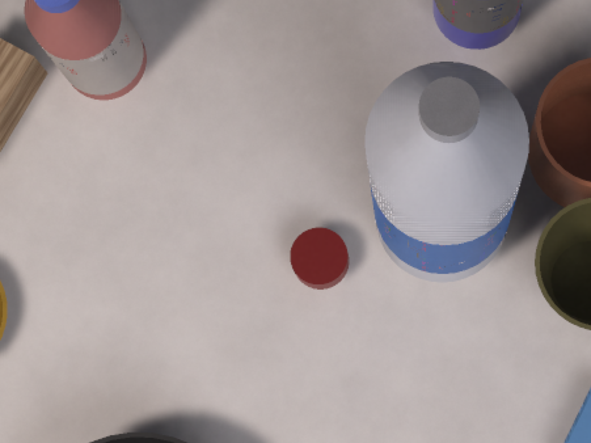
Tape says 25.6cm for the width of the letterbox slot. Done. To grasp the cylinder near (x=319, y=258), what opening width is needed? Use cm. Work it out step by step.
Distance ≈ 114.2 cm
Edges: (290, 258), (347, 258)
Size in pixels = 347 − 290 = 57 px
Focal length ≈ 1760 px
Actual size = distance × size in pixels / focal length = 114.2 × 57 / 1760 = 3.7 cm
